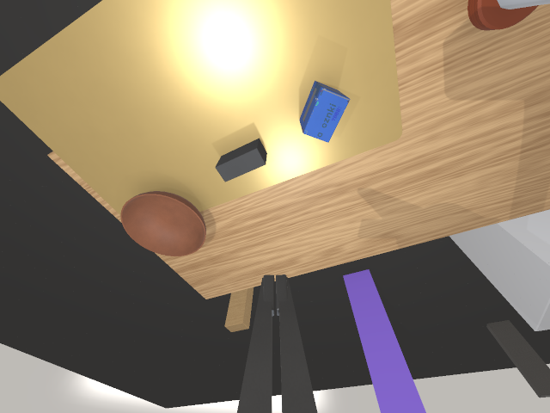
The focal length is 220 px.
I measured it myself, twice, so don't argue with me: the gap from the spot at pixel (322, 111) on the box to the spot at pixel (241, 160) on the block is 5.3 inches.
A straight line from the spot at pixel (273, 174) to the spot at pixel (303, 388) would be 13.5 inches long.
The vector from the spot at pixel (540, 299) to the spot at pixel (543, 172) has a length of 32.2 inches.
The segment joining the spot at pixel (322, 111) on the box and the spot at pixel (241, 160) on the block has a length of 5.3 inches.
